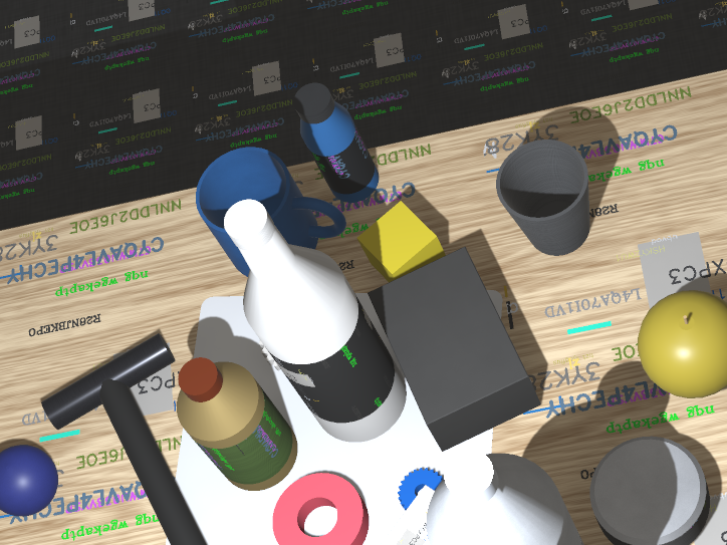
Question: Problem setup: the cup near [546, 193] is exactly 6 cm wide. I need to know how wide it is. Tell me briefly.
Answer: 6 cm

